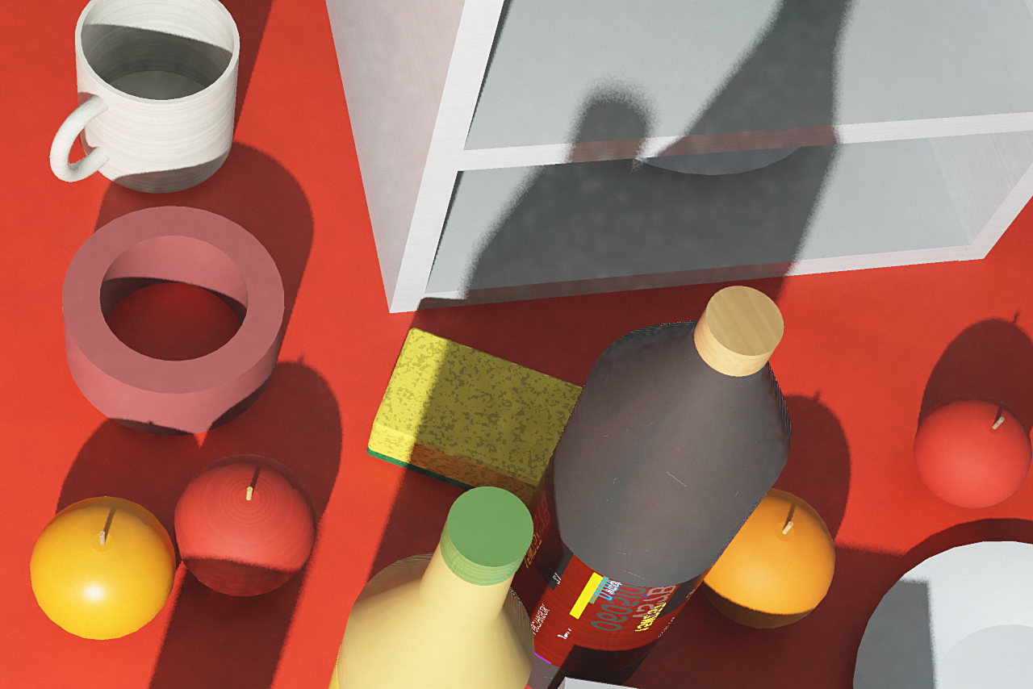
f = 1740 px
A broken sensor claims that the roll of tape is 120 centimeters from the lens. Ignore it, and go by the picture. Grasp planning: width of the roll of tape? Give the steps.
Distance from the camera ≈ 90.0 cm
Edge pixels: (64, 320), (282, 320)
Size in the image = 282 − 64 = 218 px
Actual size = distance from the camera × size in the image / focal length = 90.0 × 218 / 1740 = 11.3 cm
